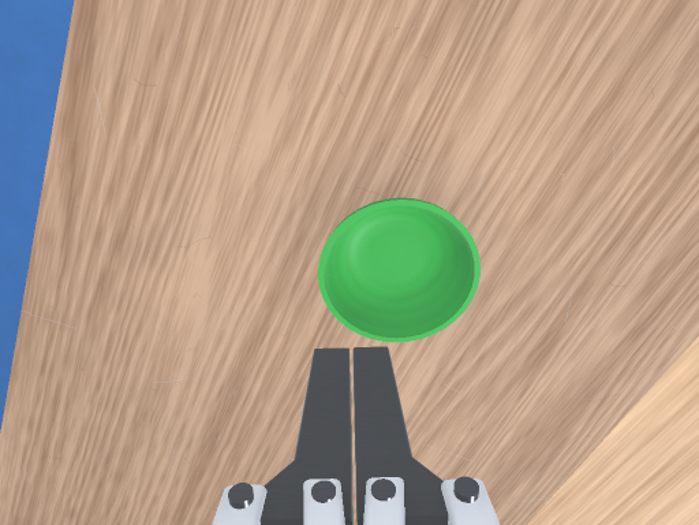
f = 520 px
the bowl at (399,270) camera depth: 29 cm.
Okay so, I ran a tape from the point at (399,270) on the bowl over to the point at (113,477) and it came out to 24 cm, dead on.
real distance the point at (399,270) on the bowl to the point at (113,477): 24 cm.
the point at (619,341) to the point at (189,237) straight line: 24 cm.
